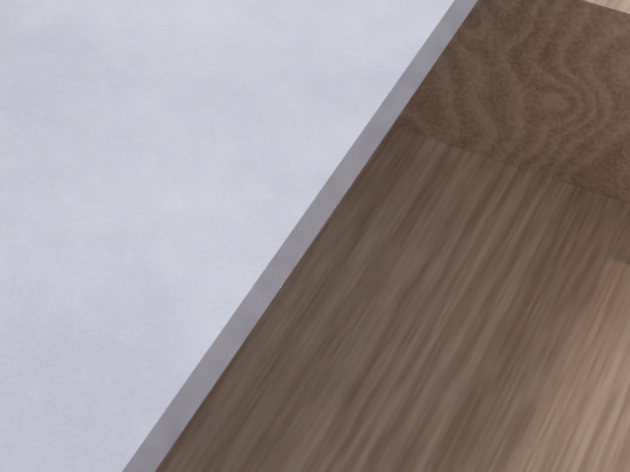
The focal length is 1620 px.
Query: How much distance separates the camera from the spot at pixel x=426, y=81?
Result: 0.45 metres
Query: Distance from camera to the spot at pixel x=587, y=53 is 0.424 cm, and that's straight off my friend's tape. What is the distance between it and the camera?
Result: It looks closer to 0.424 metres, so I'd double-check that 0.424 cm.
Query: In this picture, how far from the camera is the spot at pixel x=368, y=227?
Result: 0.431 metres
